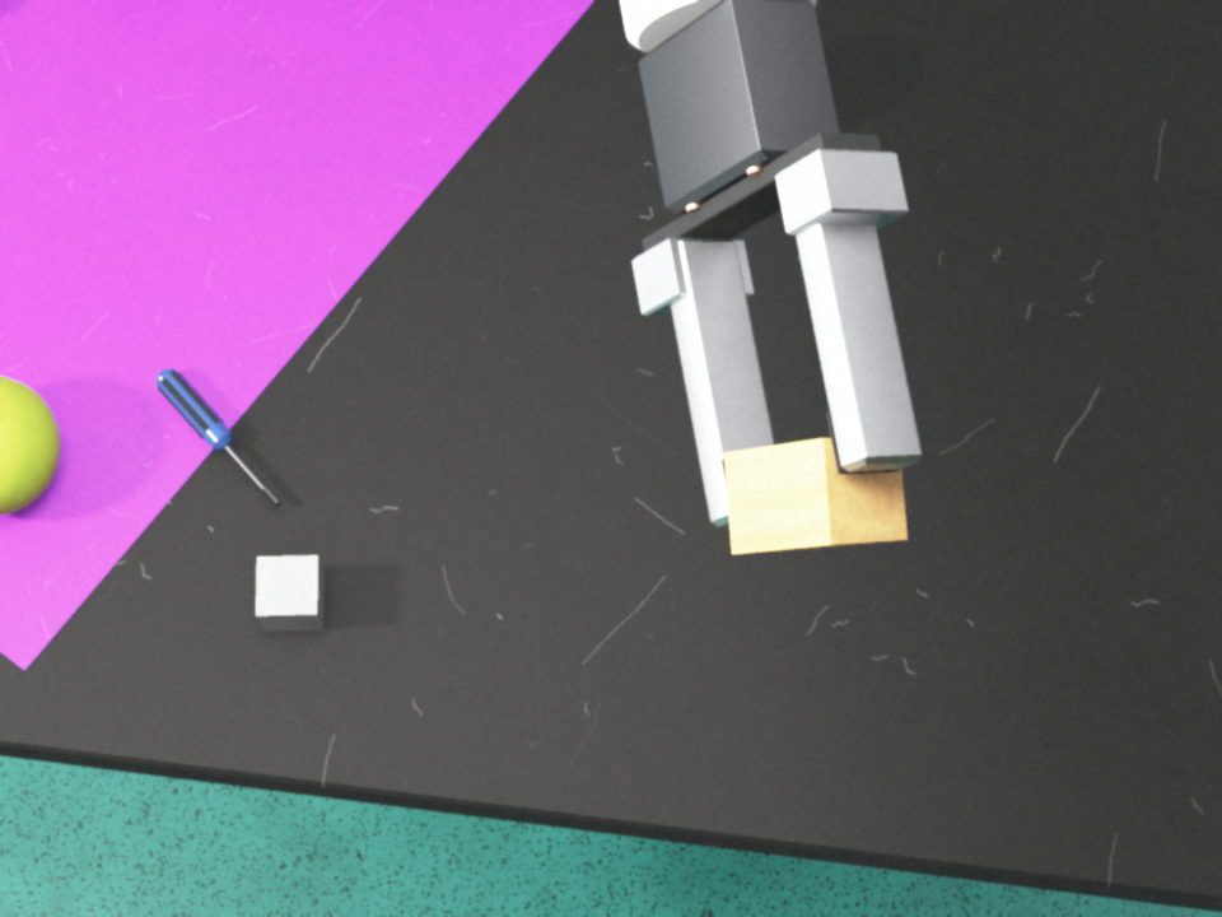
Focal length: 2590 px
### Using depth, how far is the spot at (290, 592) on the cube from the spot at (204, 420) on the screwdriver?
9.8 cm

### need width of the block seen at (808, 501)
3.2 cm

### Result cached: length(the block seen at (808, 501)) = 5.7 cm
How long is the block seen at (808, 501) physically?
5.7 cm

